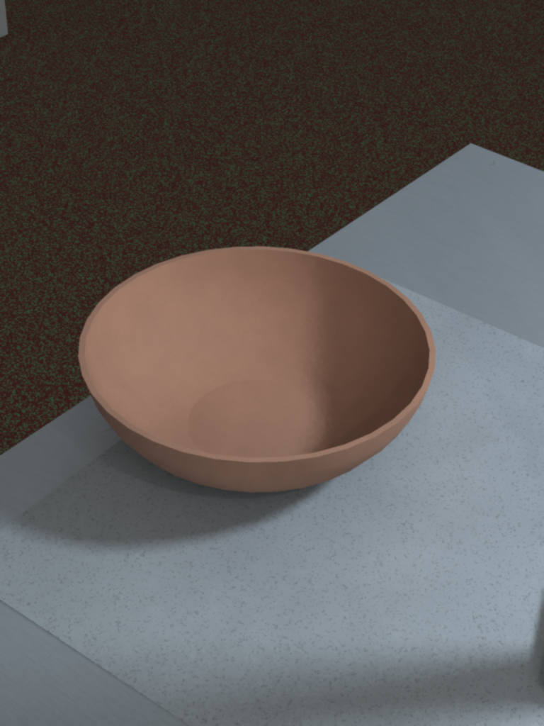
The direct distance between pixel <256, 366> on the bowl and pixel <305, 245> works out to 126.3 centimeters.
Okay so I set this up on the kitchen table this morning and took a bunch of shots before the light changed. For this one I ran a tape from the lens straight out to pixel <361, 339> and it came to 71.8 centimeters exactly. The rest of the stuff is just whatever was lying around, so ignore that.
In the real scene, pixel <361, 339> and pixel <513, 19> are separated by 195.2 centimeters, point to point.
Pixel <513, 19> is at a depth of 253.5 centimeters.
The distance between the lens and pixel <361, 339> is 71.8 centimeters.
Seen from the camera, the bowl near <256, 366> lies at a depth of 73 centimeters.
